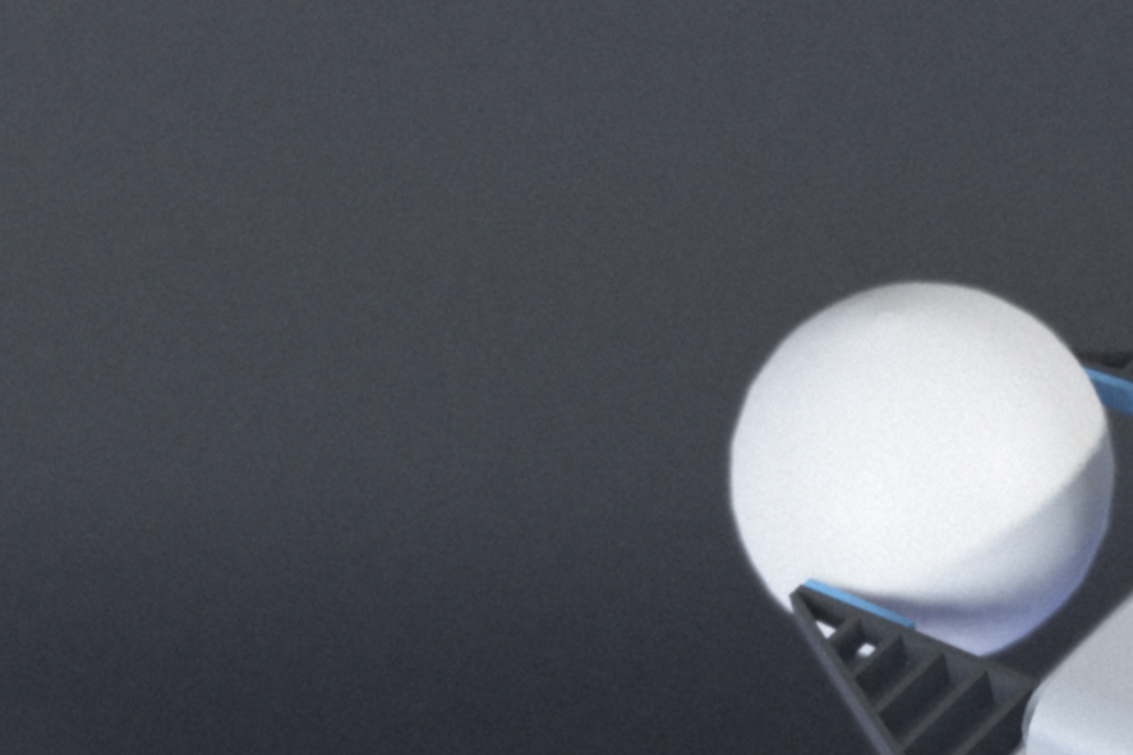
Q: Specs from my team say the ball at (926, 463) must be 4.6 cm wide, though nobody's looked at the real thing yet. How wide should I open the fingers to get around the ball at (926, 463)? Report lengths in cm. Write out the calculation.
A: Depth: about 43.3 cm
Endpoints: (741, 418), (1108, 502)
Size in the image = sqrt((1108 - 741)^2 + (502 - 418)^2) = 376 px
Focal length: about 2540 px
Actual size = depth * size in the image / focal length = 43.3 * 376 / 2540 = 6.4 cm
